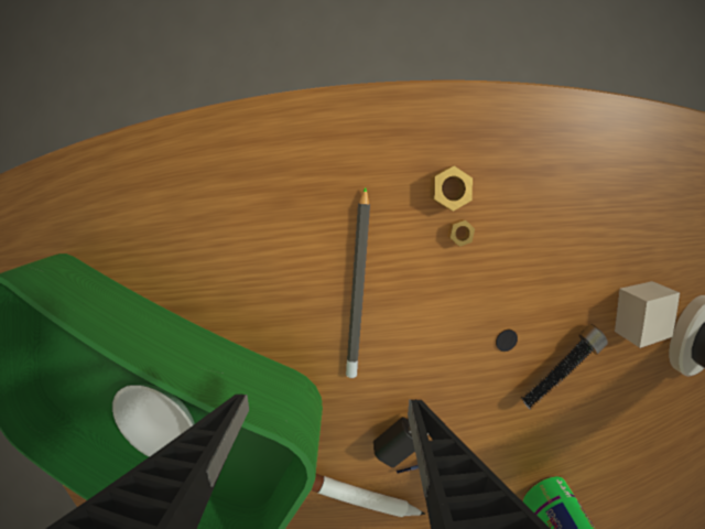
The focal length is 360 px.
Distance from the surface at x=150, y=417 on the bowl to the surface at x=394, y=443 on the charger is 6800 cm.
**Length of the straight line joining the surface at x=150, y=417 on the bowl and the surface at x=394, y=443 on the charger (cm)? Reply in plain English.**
Roughly 21.7 cm. The 6800 cm figure must have the wrong number or unit.

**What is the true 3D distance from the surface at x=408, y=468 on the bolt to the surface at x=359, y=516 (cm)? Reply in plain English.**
~8.9 cm

